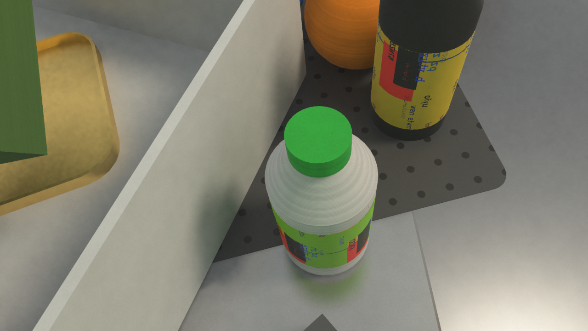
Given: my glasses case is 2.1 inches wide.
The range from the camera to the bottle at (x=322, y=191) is 8.3 inches.
